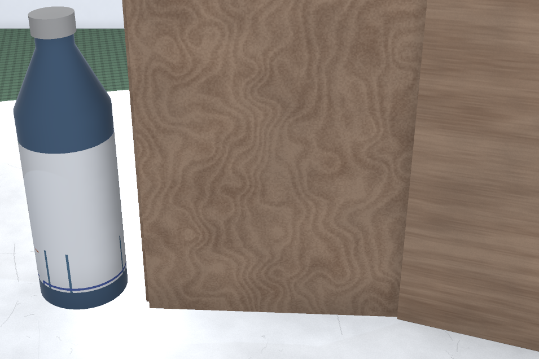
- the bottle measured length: 0.22 meters
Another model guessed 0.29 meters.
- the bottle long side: 0.22 meters
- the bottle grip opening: 0.06 meters
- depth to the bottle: 0.53 meters
